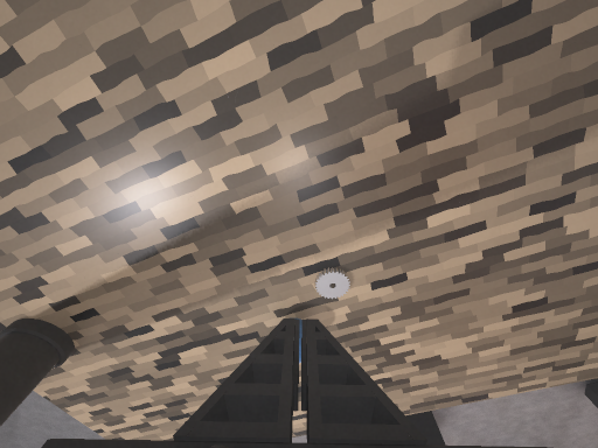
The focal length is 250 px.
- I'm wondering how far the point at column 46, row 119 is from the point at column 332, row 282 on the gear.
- 34 cm.
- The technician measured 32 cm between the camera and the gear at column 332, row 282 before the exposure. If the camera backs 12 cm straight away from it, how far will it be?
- 44 cm.
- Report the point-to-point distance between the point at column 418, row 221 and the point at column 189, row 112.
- 26.6 cm.
